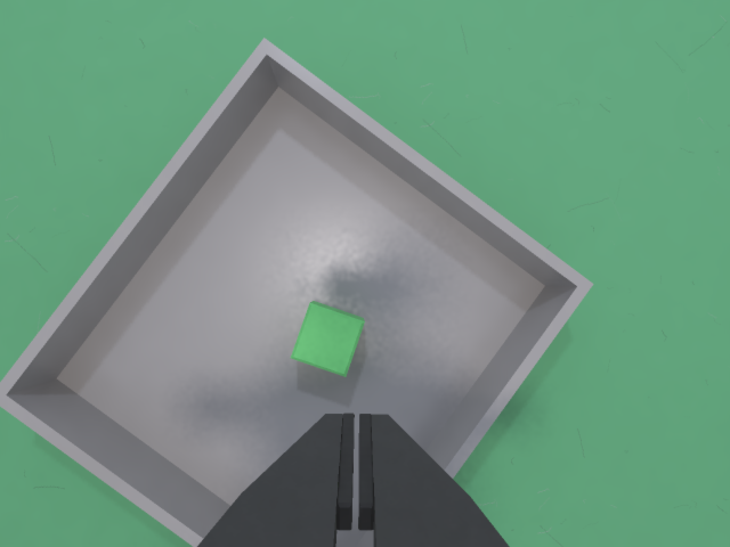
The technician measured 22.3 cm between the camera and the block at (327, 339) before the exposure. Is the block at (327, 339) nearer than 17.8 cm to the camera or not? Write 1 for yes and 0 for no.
0
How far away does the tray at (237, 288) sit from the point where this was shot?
Around 24.9 cm
